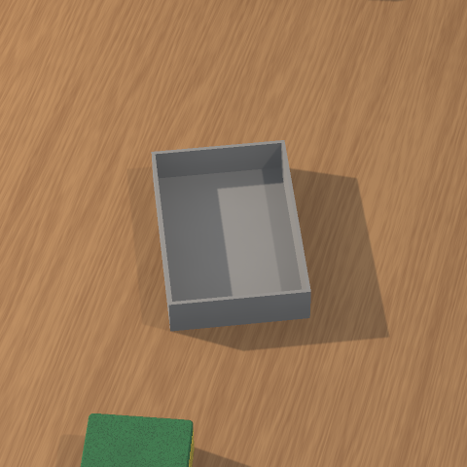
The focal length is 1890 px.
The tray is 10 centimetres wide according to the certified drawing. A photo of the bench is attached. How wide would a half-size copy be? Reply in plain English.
It works out to 5 centimetres.

